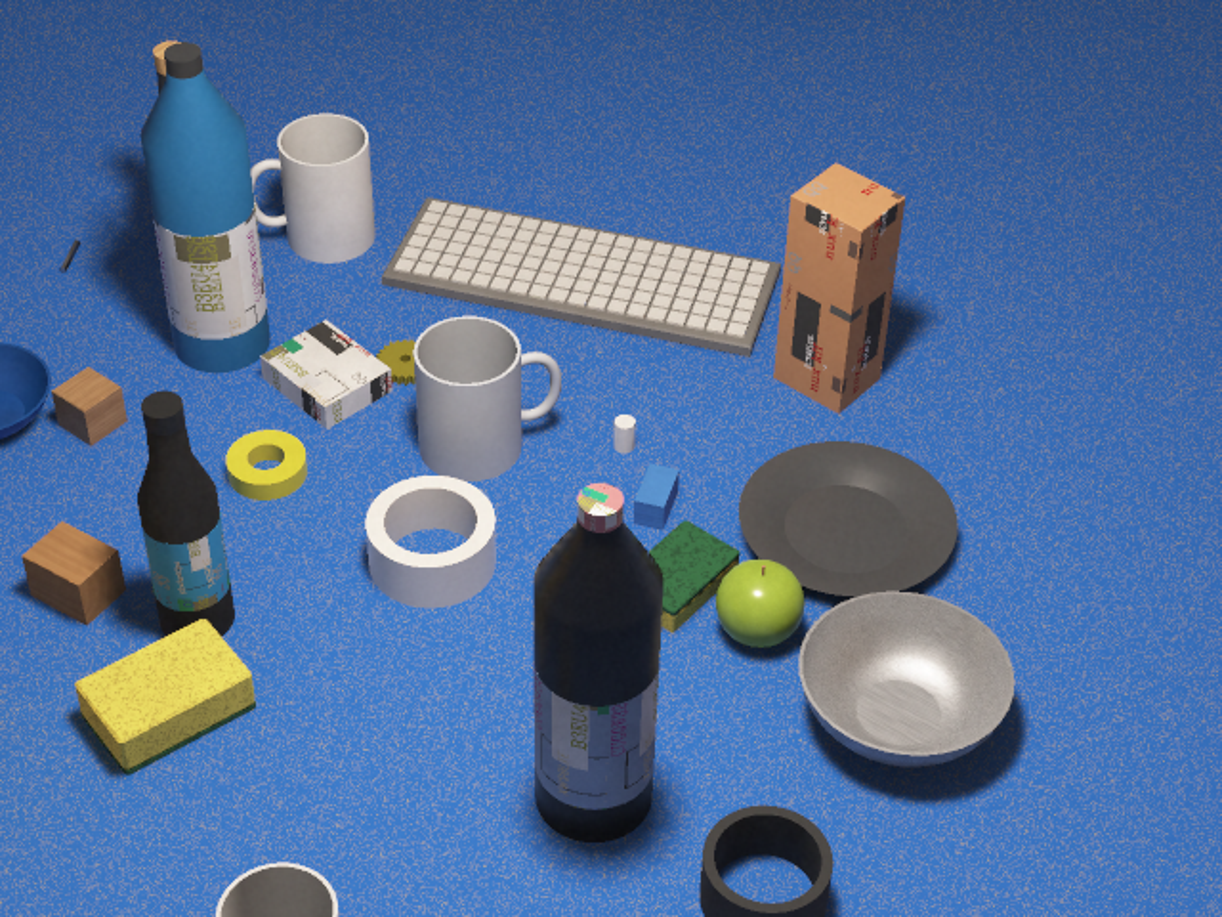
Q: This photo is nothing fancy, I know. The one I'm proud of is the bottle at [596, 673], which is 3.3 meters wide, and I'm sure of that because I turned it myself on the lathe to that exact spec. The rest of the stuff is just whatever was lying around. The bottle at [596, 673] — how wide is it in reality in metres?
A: I think there's been a mix-up: it looks like 0.08 meters, not 3.3 meters.
